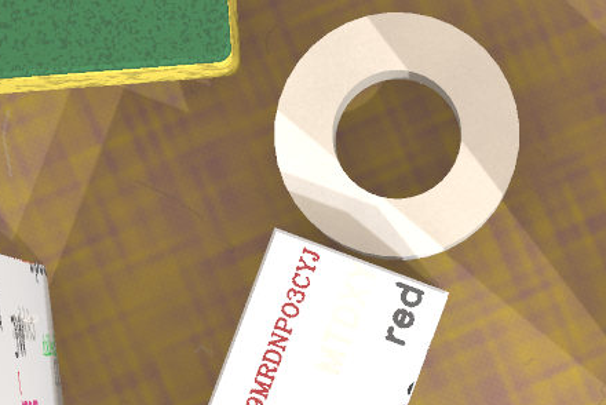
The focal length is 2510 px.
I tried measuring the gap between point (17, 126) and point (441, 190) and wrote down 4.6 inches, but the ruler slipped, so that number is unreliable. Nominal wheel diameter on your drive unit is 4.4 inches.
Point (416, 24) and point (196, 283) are 3.4 inches apart.
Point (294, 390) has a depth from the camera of 23.5 inches.
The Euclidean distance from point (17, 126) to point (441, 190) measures 4.4 inches.
